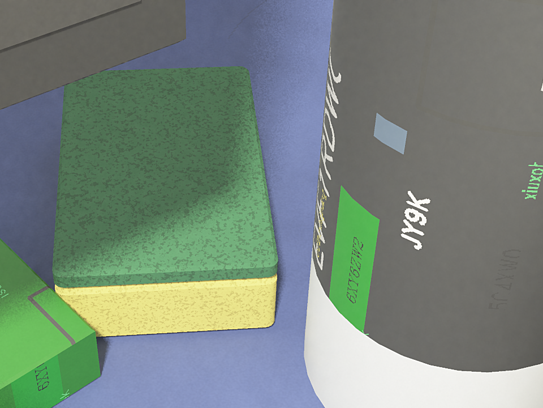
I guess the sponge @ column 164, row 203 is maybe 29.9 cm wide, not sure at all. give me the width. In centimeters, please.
6.1 cm

